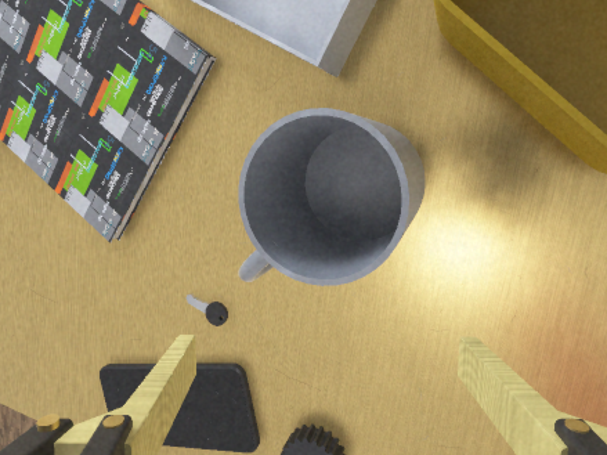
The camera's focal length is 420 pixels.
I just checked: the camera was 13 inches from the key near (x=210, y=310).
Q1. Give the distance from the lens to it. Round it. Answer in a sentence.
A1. The depth is 13 inches.

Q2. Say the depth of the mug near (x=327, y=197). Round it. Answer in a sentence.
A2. It's 11 inches away.

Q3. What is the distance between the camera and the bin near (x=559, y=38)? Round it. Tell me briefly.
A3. 9 inches from the camera.

